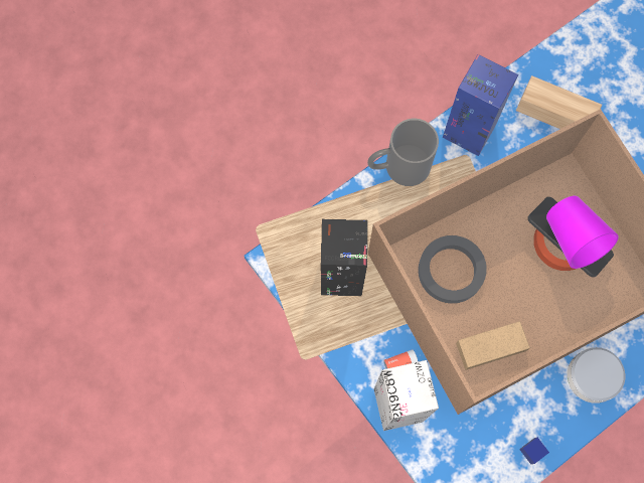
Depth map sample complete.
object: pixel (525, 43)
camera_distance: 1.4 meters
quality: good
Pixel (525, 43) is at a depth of 1.4 meters.
